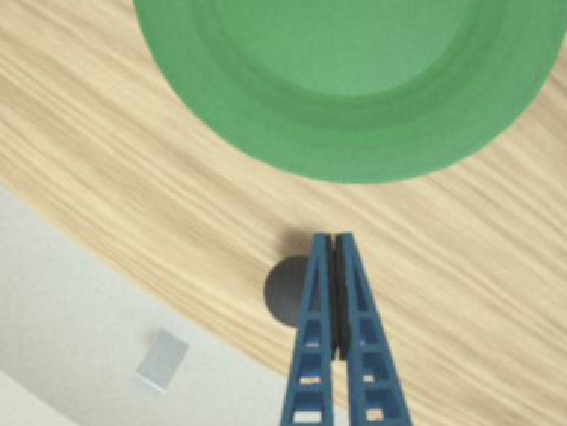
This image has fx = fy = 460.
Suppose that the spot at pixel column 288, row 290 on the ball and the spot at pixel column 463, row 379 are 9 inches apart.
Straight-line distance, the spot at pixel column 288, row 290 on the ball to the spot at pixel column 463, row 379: 9 inches.
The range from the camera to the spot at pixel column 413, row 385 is 18 inches.
